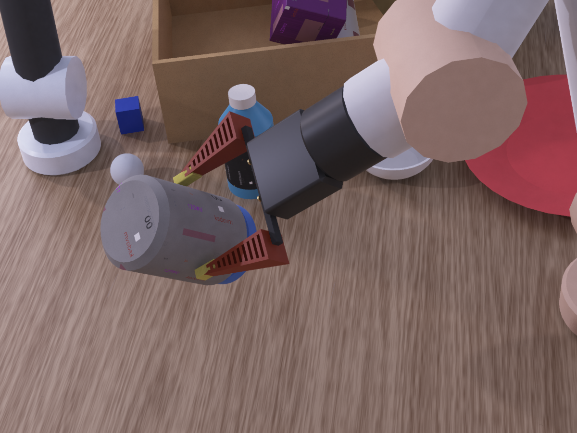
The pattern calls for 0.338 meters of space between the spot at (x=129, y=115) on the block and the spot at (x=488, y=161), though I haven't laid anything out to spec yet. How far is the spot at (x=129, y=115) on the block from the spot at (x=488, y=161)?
Around 0.447 meters
